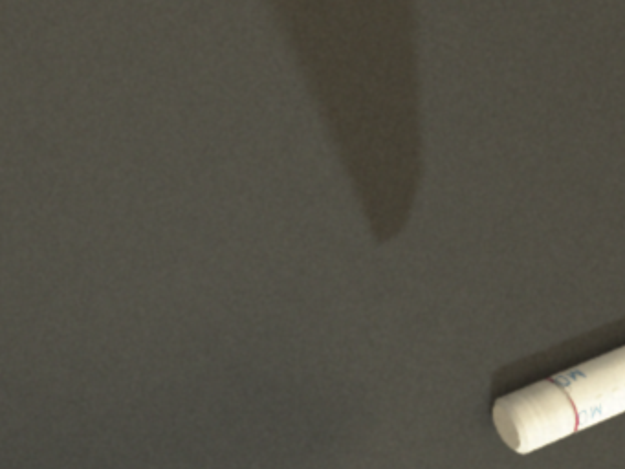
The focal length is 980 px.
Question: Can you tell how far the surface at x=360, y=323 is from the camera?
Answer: 15.9 cm from the camera.

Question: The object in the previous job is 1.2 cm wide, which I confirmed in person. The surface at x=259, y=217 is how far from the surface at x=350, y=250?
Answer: My estimate is 1.8 cm.

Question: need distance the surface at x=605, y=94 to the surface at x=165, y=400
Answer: Roughly 8.1 cm.

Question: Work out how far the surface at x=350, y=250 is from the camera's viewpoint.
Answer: Looks like 14.9 cm.

